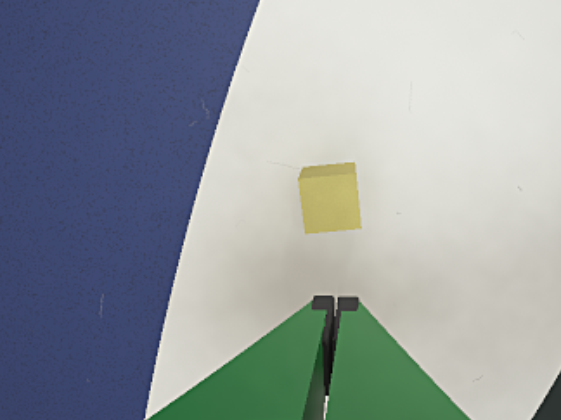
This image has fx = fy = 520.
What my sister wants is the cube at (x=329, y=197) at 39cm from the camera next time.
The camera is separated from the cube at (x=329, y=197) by 26cm.
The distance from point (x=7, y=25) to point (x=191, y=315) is 22cm.
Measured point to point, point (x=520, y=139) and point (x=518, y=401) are 19cm apart.
